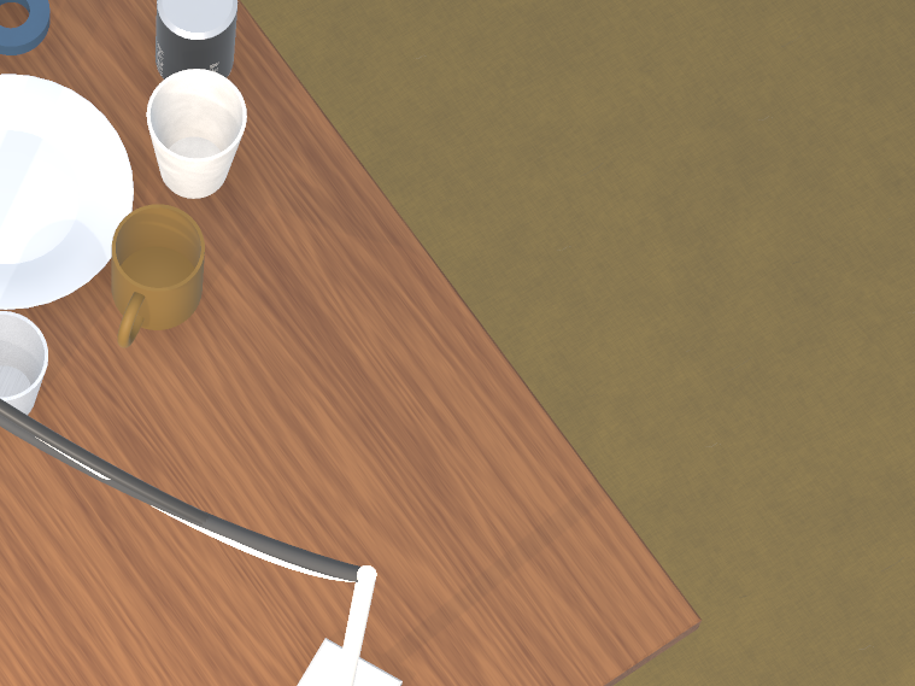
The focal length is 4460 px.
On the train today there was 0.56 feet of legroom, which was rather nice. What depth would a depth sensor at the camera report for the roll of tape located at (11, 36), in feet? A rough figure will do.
12
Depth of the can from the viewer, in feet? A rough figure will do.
12
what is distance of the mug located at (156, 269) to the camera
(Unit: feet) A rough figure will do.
12
